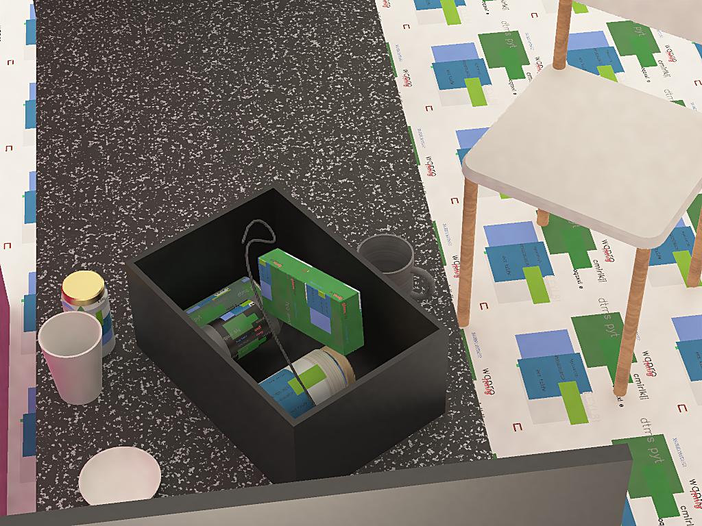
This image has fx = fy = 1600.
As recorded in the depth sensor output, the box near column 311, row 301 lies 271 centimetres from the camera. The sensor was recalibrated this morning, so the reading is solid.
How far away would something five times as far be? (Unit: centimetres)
1355 centimetres
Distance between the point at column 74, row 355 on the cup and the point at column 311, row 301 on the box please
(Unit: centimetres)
47 centimetres
